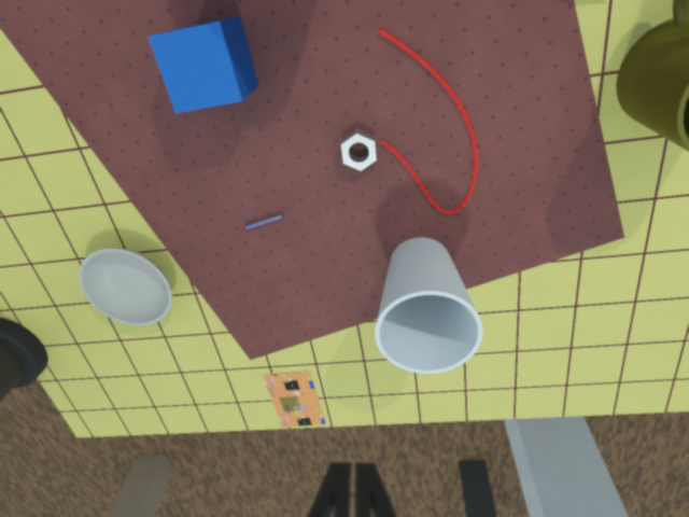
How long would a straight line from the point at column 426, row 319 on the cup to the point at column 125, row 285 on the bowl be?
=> About 29.5 cm.
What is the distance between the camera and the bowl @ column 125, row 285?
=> About 46.3 cm.
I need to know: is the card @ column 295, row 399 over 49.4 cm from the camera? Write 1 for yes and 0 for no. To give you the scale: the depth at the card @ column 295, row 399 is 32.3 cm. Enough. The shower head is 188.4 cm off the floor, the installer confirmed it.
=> 0.
